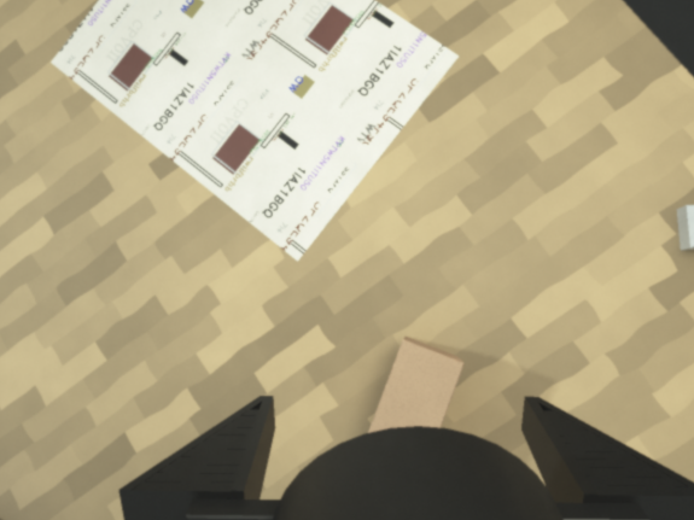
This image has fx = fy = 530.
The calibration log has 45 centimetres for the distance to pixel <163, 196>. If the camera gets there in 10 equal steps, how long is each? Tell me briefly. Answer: That comes to 4.5 centimetres.
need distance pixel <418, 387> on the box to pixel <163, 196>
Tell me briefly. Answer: The straight-line distance between pixel <418, 387> on the box and pixel <163, 196> is 26.8 centimetres.
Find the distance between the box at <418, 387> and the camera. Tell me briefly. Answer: Relative to the camera, the box at <418, 387> sits at a depth of 34.3 centimetres.
